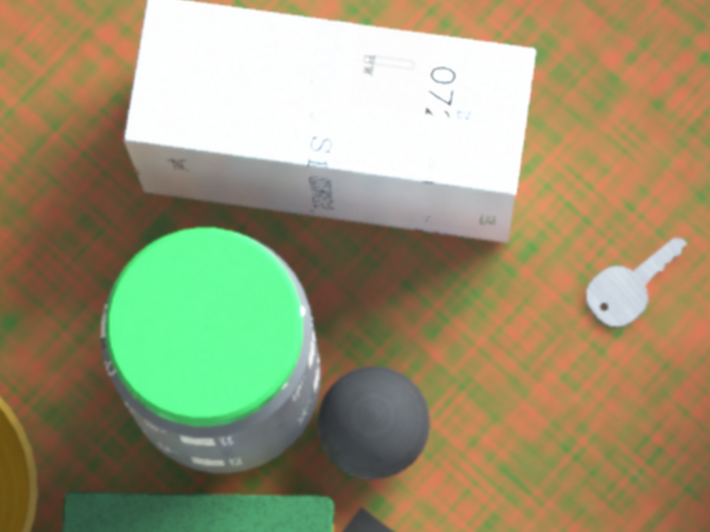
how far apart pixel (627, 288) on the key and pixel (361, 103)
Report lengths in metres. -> 0.161
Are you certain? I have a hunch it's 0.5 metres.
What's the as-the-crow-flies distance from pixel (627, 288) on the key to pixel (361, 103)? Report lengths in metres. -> 0.161
